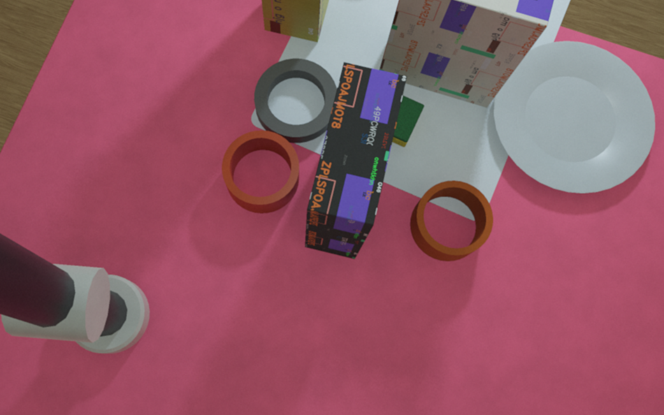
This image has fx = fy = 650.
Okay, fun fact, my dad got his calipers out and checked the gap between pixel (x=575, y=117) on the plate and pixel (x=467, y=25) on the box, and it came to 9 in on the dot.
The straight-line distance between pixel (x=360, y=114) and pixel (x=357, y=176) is 2 in.
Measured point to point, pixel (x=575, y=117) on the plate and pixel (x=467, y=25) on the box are 9 in apart.
